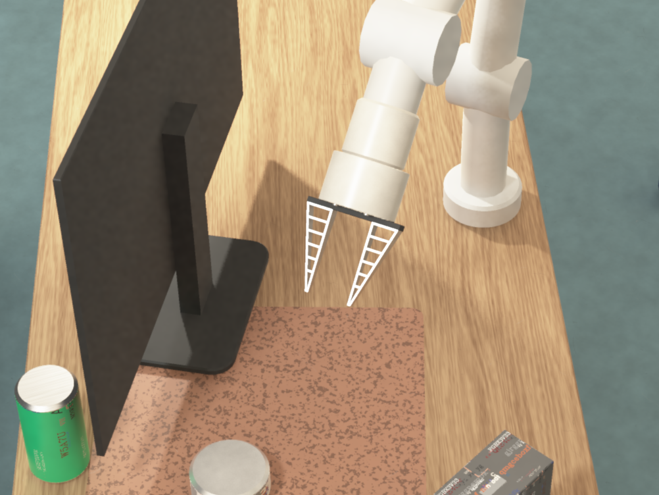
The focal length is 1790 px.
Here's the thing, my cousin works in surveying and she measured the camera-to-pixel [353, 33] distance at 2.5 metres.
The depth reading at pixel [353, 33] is 2.5 metres.
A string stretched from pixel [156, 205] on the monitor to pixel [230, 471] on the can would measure 0.3 metres.
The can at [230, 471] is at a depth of 1.9 metres.
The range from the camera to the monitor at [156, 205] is 1.9 metres.
